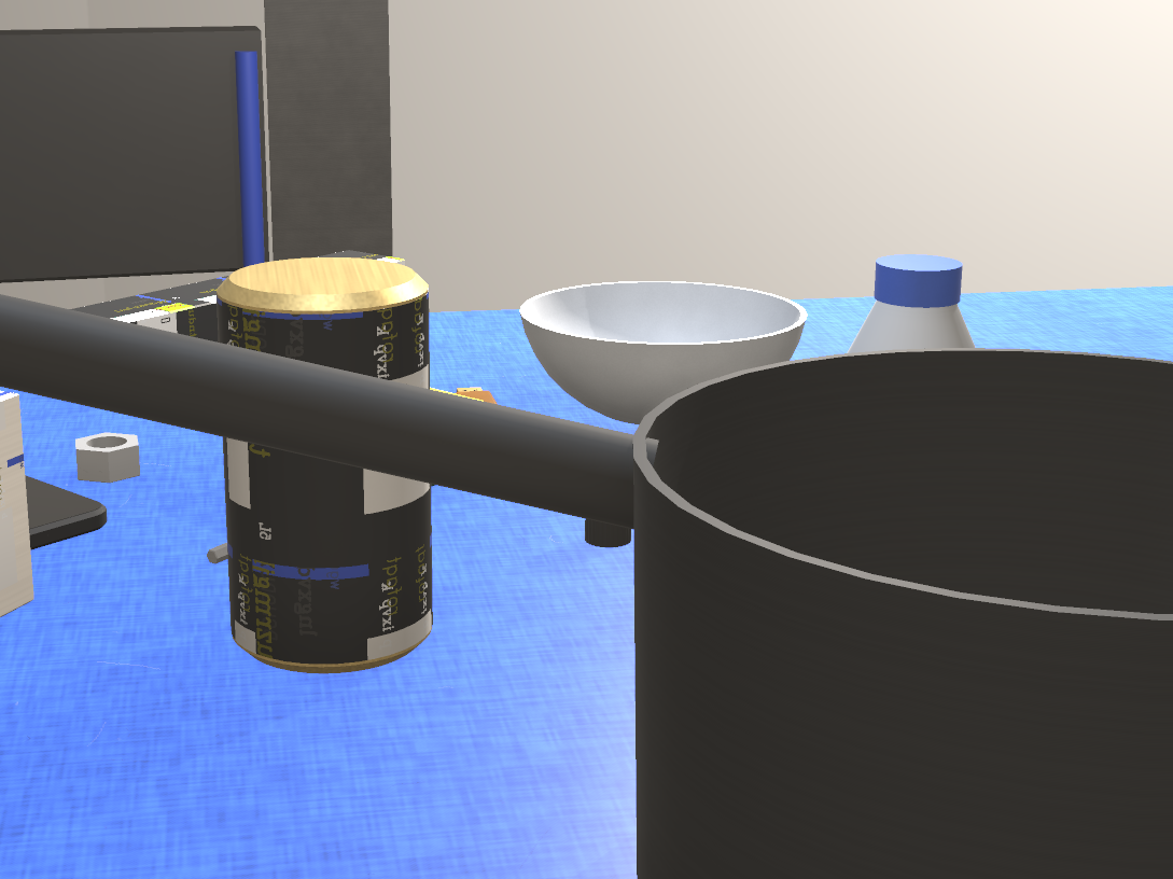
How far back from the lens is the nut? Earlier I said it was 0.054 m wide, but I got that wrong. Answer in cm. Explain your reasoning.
True size ≈ 2.5 cm
Endpoints: (76, 459), (138, 455)
Size in pixels = √((138 − 76)² + (459 − 455)²) = 62 px
Focal length ≈ 1840 px
Distance from the camera = focal length × true size ÷ size in pixels = 1840 × 2.5 ÷ 62 = 74.2 cm
